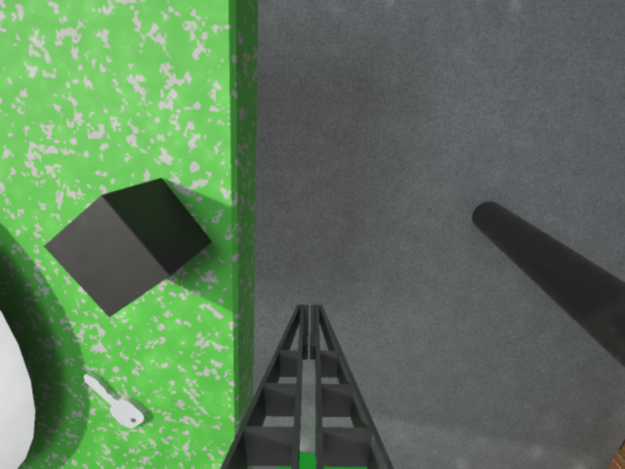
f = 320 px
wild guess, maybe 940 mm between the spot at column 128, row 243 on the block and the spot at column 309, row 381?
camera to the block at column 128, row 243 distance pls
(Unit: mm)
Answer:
The camera is 112 mm from the block at column 128, row 243.
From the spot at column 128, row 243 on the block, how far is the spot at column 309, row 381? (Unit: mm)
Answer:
I'd say 1289 mm.
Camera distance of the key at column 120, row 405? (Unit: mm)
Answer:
Estimated at 187 mm.
